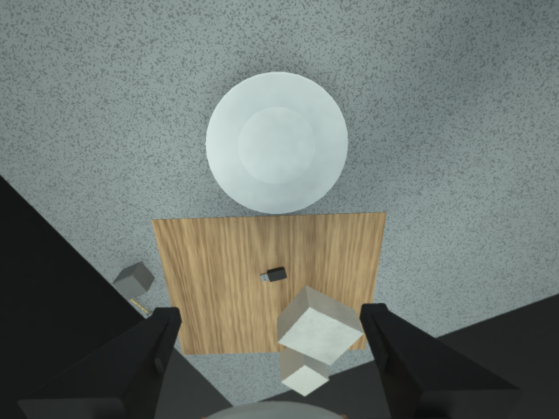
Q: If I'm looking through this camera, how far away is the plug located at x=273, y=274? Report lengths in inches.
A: 16.7 inches.
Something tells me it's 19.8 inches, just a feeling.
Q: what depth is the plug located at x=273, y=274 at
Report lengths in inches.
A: 16.7 inches.
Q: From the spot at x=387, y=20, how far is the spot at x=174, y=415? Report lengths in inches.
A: 100.4 inches.
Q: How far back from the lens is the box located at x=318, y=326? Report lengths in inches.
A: 16.5 inches.
